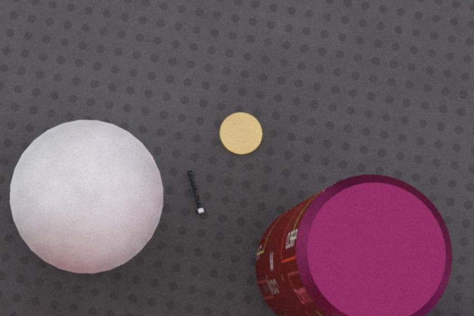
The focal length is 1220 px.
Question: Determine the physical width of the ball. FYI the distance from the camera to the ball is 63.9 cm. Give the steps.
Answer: Depth ≈ 63.9 cm (given)
Endpoints: (25, 241), (147, 150)
Size in the image = √((147 - 25)² + (241 - 150)²) = 152 px
Physical size = depth × size in the image / focal length = 63.9 × 152 / 1220 = 8.0 cm
